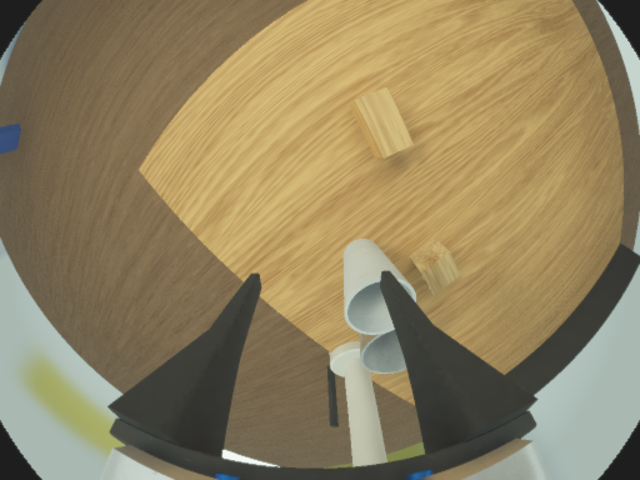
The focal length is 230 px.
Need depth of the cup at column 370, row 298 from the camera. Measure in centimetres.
In camera coordinates, the cup at column 370, row 298 has a depth of 25 cm.
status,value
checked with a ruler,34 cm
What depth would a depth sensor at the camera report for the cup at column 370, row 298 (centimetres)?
The z-distance from the camera to the cup at column 370, row 298 is 34 cm.
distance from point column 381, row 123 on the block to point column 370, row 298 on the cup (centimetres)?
Between point column 381, row 123 on the block and point column 370, row 298 on the cup, the distance is 25.4 cm.
